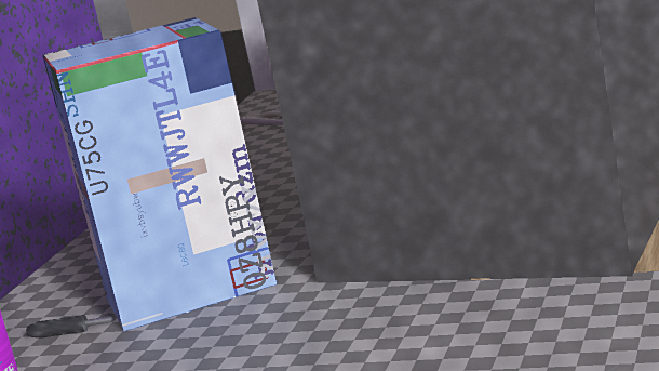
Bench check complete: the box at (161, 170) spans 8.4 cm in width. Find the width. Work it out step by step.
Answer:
Actual size = 8.4 cm (your figure)
No estimate is needed, so the answer is 8.4 cm.
